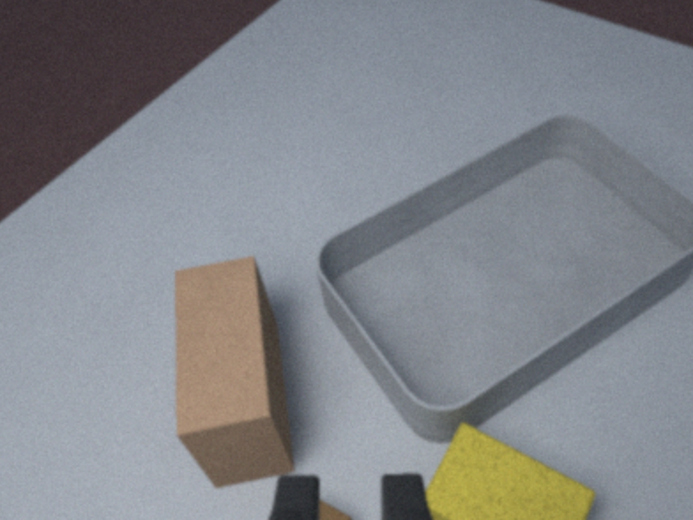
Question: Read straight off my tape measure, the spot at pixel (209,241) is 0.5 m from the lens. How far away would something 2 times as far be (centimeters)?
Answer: That comes to 100 centimetres.

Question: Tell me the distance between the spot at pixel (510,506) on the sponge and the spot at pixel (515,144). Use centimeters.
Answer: Straight line: 24.2 centimetres.

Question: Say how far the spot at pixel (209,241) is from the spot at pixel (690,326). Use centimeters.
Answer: Straight line: 32.6 centimetres.

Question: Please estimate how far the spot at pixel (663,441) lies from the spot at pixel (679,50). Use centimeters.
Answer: It comes to 35.5 centimetres.

